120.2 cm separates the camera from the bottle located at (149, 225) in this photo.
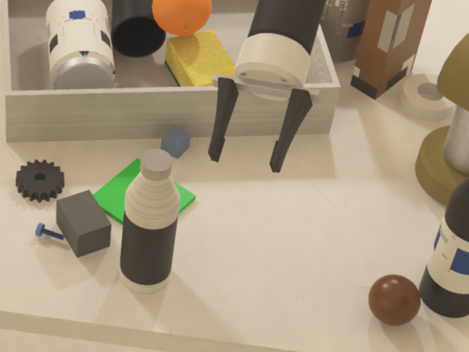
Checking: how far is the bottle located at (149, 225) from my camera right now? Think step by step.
Depth = 120.2 cm (given)
Answer: 120.2 cm
